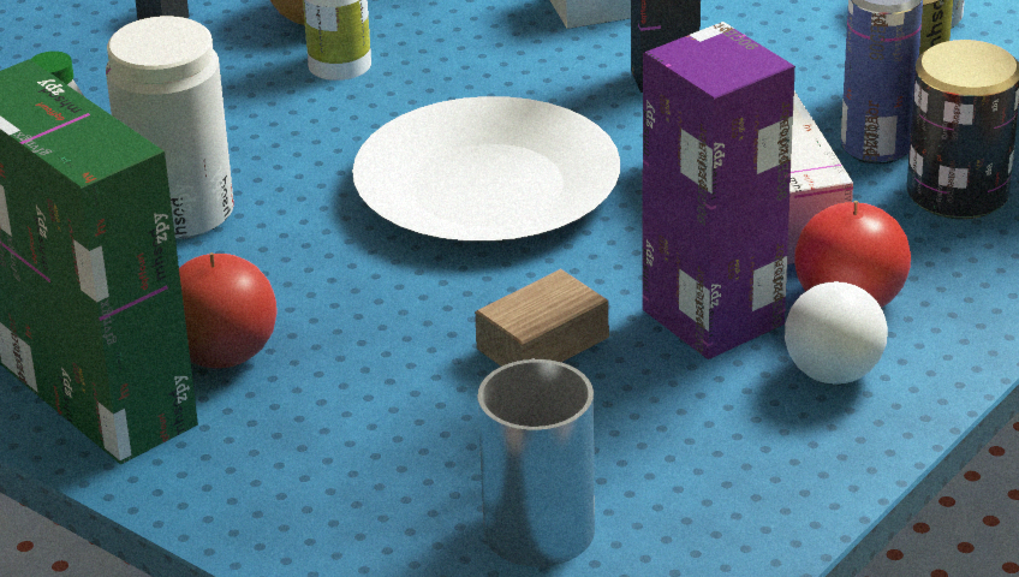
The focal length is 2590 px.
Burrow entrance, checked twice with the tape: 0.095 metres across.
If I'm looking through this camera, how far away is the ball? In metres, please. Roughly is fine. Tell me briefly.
It's roughly 1.7 metres from the lens.
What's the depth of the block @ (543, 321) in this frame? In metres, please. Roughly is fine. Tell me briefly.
Roughly 1.7 metres.
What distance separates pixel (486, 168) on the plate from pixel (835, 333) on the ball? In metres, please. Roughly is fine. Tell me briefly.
It's about 0.4 metres.
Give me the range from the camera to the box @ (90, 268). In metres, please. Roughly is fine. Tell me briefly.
1.6 metres from the camera.
